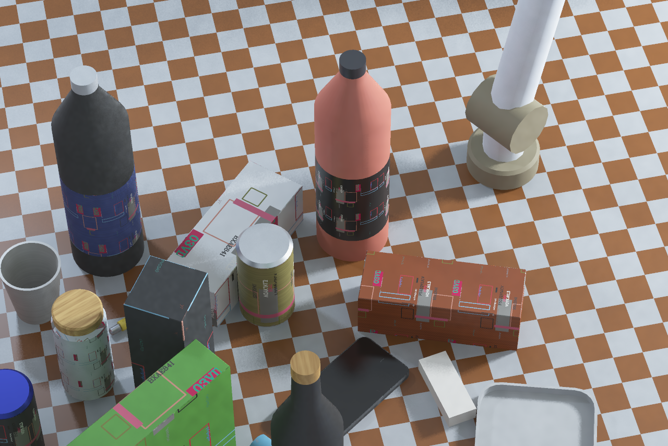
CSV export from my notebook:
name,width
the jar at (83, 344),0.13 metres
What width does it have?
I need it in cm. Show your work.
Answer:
Actual span ≈ 13.0 cm (from the question)
So the width is 13.0 cm.
